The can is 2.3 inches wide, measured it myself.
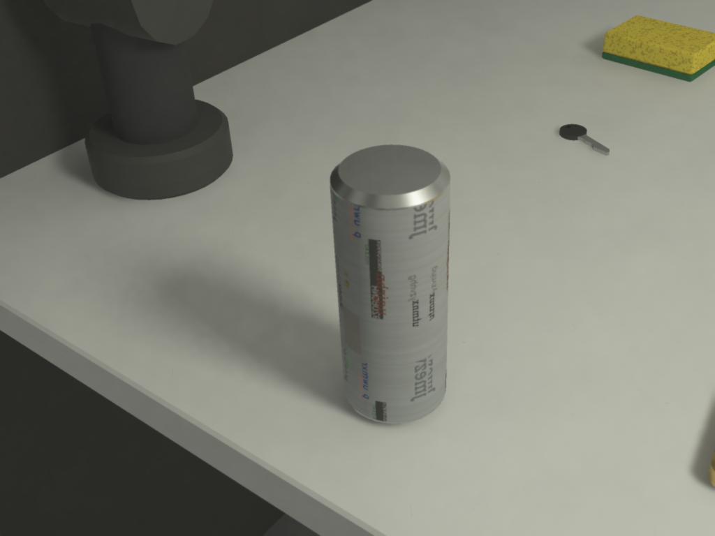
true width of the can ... 2.3 inches.
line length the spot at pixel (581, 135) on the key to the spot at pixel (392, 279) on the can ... 15.7 inches.
